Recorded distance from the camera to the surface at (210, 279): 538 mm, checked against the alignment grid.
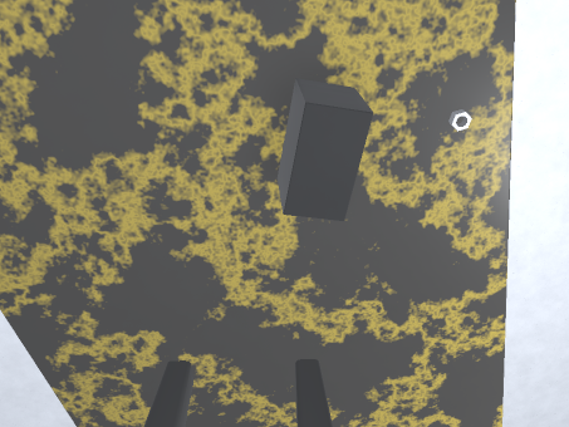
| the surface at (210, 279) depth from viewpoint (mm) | 538 |
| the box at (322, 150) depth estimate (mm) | 395 |
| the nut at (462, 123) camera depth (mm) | 469 |
